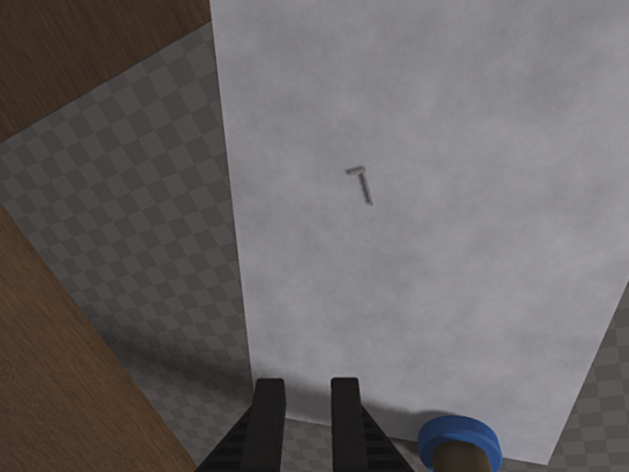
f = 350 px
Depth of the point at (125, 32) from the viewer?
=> 895 mm
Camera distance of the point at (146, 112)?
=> 318 mm
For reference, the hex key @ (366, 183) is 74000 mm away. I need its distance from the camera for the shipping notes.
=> It looks closer to 300 mm, so I'd double-check that 74000 mm.
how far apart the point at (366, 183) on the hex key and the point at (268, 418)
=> 226 mm
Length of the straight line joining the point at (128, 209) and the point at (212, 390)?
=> 258 mm
